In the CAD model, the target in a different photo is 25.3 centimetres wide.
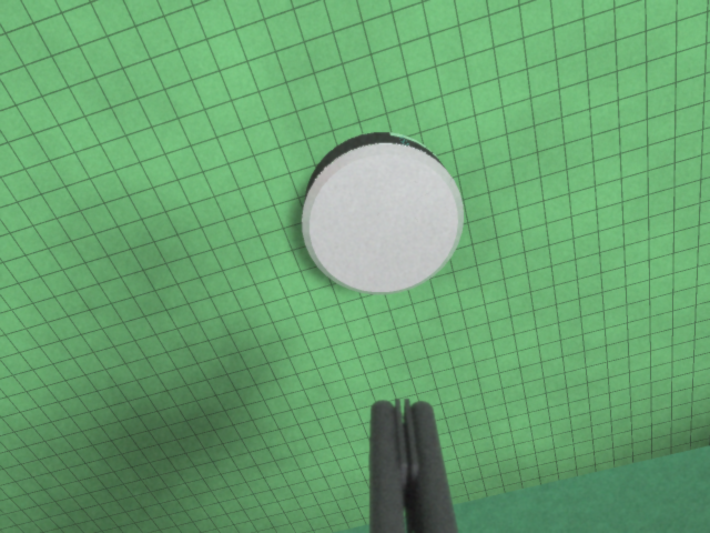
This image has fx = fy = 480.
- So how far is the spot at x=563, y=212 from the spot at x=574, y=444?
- roughly 20.1 centimetres
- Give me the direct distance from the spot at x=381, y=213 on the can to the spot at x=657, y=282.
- roughly 19.8 centimetres
